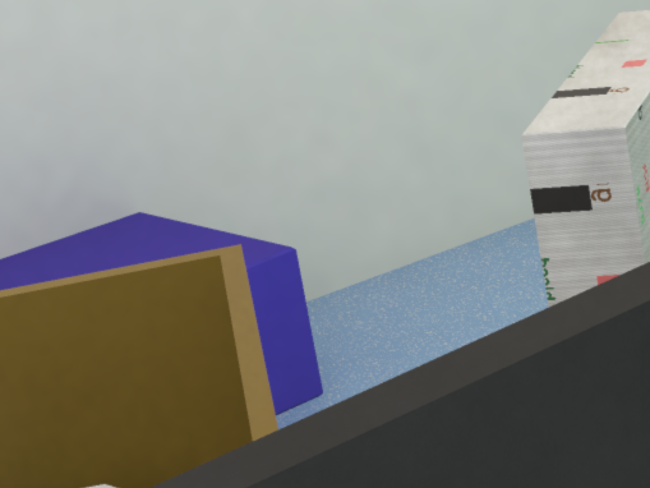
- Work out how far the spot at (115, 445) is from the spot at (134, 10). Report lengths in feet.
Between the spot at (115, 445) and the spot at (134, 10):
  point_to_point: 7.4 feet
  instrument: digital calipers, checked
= 7.4
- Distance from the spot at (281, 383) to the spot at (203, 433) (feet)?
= 6.7
